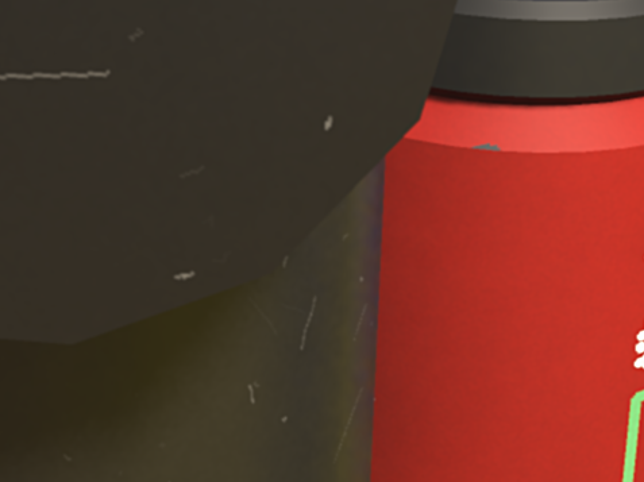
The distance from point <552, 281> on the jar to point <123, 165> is 15 cm.
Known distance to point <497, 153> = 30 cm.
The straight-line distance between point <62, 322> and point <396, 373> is 15 cm.
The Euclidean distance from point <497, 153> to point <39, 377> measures 13 cm.
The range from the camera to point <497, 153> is 30 cm.
